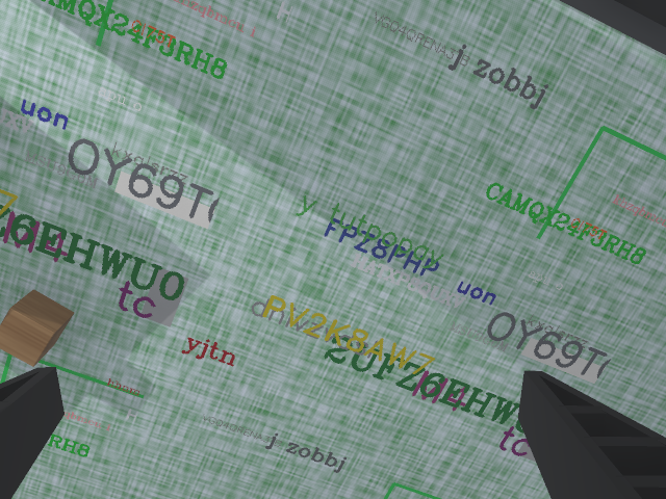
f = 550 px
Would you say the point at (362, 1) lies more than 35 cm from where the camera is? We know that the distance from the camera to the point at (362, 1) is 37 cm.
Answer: Yes.
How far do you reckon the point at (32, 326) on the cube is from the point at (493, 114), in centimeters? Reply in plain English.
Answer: Straight line: 37 cm.
